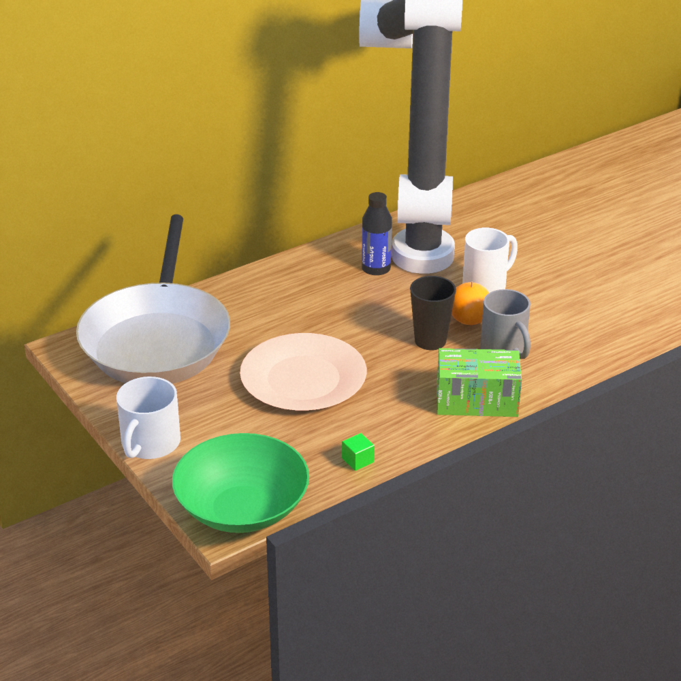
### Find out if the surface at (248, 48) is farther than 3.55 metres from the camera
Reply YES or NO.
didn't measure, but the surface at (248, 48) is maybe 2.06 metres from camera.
NO.

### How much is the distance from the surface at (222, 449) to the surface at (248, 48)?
0.88 metres.

